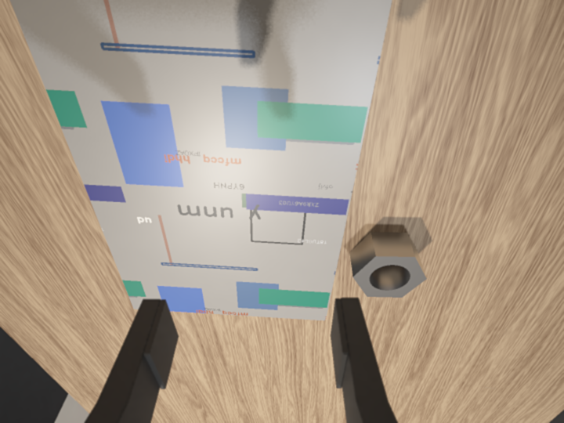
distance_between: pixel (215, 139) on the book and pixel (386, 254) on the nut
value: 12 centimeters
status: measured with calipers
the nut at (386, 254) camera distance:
21 centimeters
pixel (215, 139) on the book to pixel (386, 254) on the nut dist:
12 centimeters
